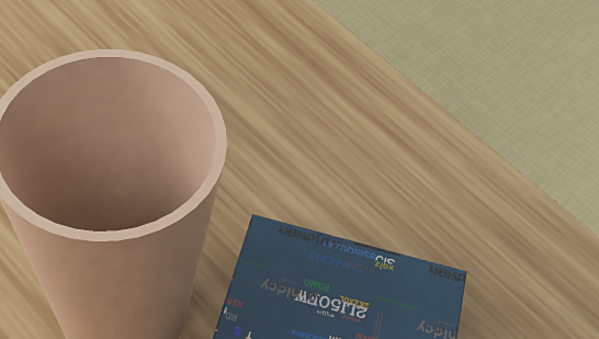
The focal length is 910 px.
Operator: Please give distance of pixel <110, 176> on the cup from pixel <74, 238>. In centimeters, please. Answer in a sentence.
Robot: I'd say 8 cm.
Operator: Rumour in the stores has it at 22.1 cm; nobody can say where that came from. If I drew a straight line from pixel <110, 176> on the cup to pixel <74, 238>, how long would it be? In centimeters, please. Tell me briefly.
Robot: approx 8 cm
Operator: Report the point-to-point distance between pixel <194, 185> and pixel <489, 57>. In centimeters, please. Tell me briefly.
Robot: Just about 134.8 cm.
